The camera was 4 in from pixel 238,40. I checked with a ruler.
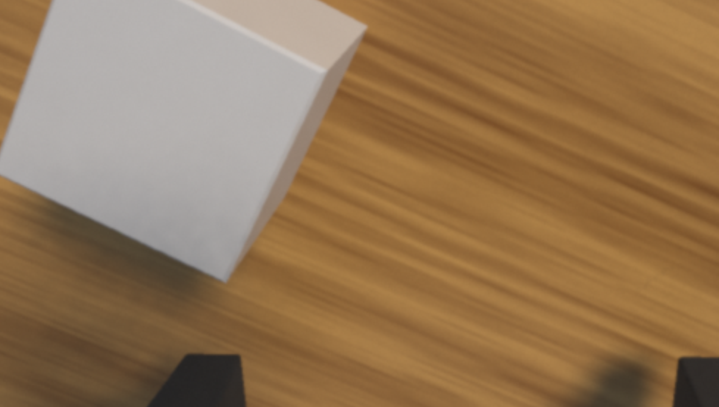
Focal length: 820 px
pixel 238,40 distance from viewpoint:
4 in
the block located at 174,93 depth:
4 in
